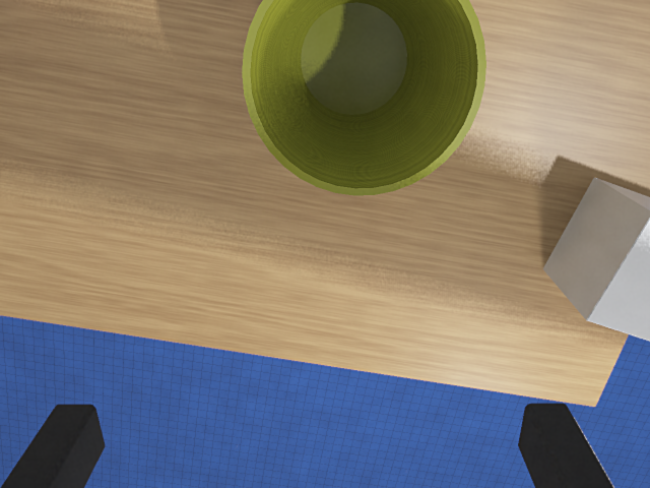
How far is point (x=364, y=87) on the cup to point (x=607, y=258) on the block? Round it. 0.15m.
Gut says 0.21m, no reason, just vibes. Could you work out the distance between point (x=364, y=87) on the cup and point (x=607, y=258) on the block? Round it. 0.15m.
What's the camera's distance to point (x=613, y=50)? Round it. 0.28m.
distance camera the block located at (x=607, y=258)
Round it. 0.27m.
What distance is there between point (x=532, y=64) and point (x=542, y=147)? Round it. 0.05m.
